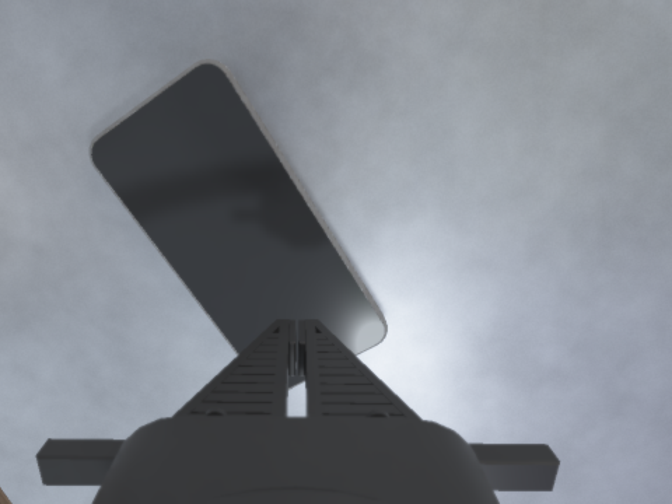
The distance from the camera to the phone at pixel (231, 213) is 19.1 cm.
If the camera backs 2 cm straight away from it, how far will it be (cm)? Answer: 21.1 cm
